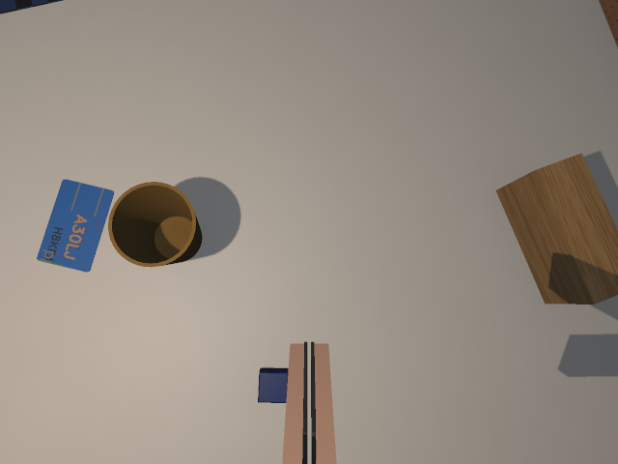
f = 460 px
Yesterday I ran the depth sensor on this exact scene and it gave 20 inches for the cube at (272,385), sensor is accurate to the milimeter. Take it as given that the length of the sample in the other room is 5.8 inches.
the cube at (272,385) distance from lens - 20 inches
